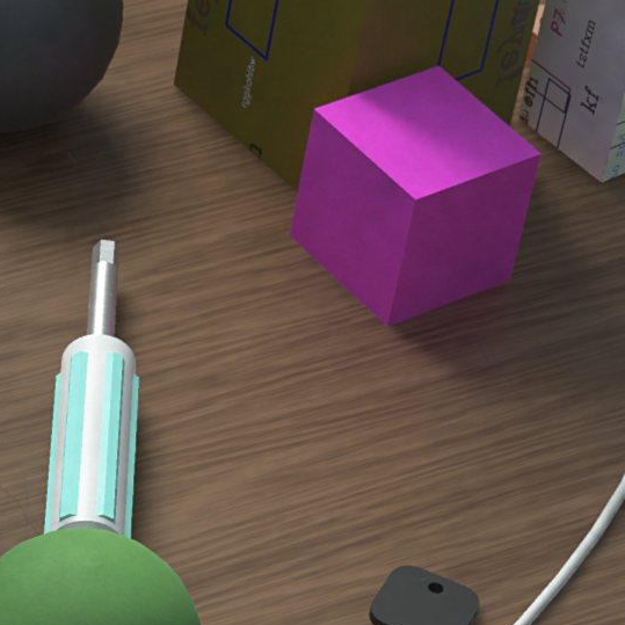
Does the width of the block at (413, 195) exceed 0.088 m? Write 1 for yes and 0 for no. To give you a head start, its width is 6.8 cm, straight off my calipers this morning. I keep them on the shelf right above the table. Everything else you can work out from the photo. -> 0
